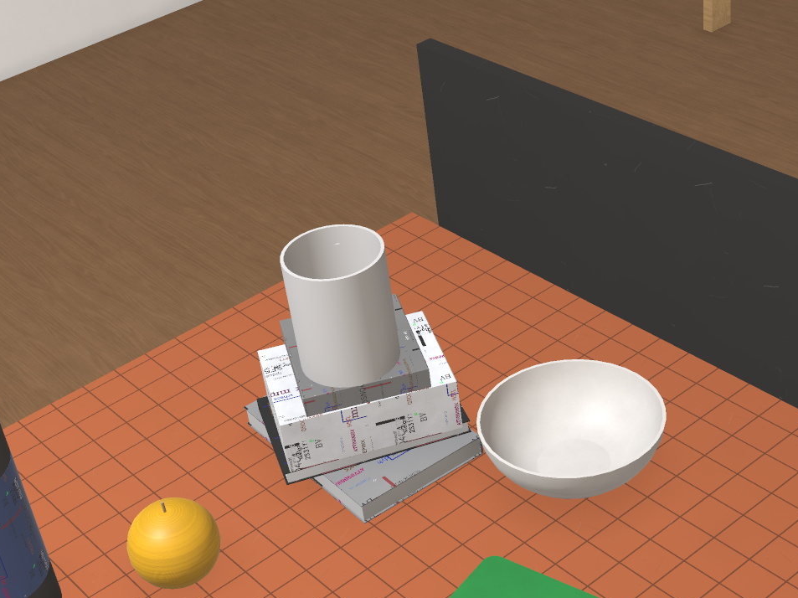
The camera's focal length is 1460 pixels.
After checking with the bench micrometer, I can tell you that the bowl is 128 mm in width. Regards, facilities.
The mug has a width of 67 mm.
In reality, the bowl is 128 mm wide.
